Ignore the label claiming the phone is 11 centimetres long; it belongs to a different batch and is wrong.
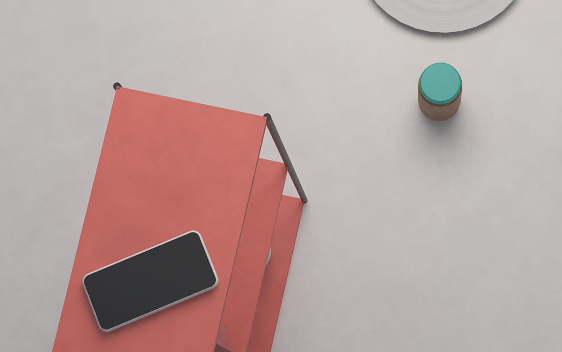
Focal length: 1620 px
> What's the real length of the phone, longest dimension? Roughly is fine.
14 centimetres
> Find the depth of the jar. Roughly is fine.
232 centimetres
